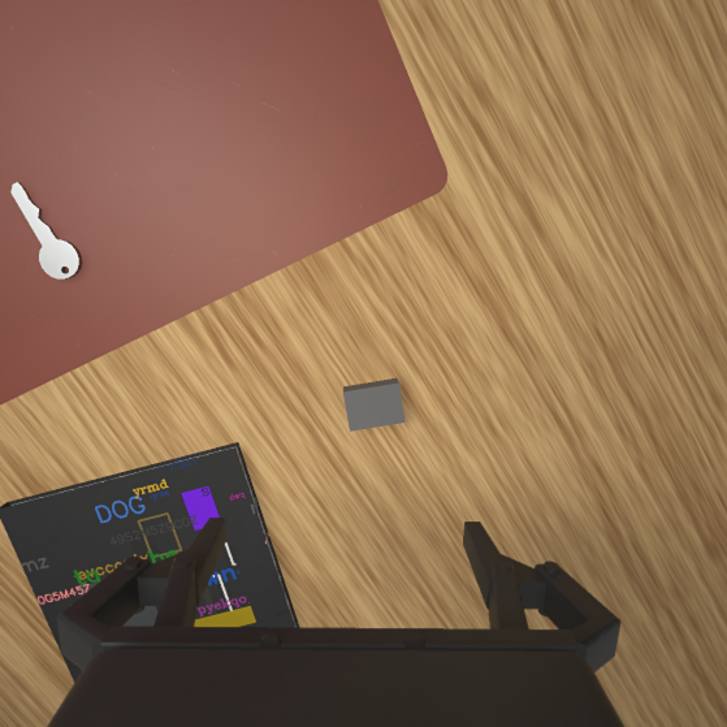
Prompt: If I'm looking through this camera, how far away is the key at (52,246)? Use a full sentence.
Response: In camera coordinates, the key at (52,246) has a depth of 25.6 centimetres.

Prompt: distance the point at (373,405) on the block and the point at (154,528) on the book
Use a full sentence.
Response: A straight line from the point at (373,405) on the block to the point at (154,528) on the book would be 14.5 centimetres long.

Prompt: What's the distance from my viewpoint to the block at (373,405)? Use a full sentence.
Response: The distance between the lens and the block at (373,405) is 27 centimetres.

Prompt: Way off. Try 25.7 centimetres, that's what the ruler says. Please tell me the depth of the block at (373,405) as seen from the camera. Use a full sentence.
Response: In camera coordinates, the block at (373,405) has a depth of 25.7 centimetres.

